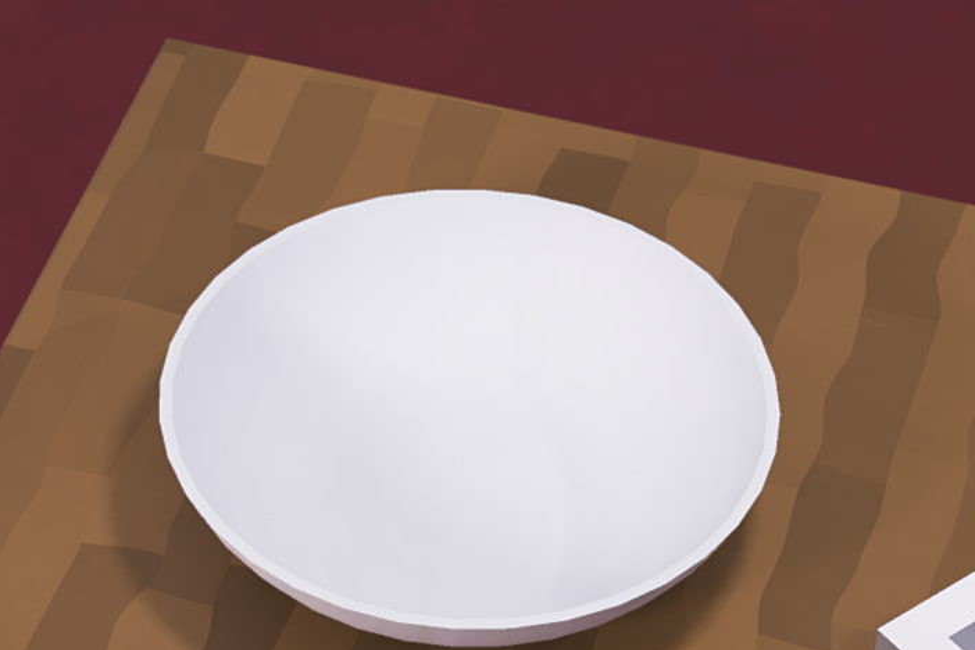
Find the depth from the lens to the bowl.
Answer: About 105.8 centimeters.
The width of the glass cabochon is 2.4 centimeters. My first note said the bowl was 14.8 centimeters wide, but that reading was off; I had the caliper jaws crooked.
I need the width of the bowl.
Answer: About 15.3 centimeters.
